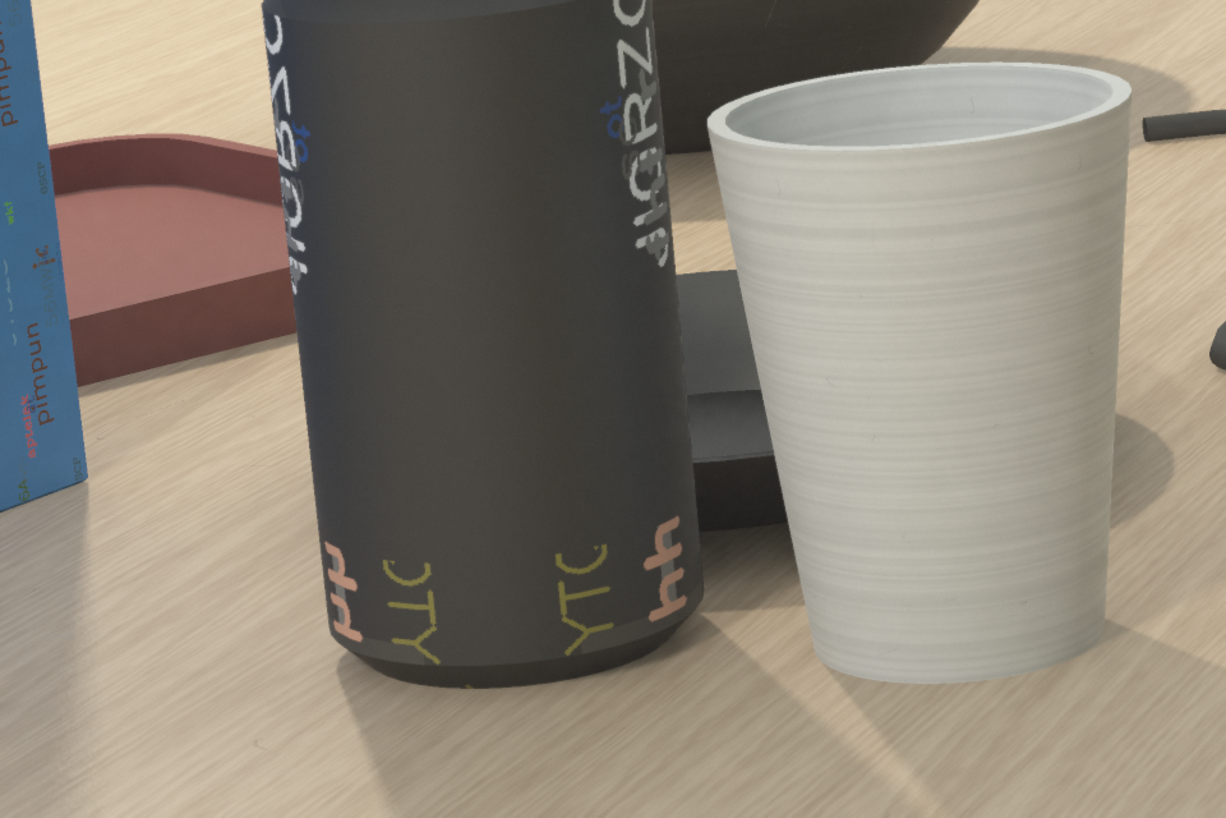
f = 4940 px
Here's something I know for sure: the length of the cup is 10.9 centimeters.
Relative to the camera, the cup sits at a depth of 79.7 centimeters.
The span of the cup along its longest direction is 10.9 centimeters.
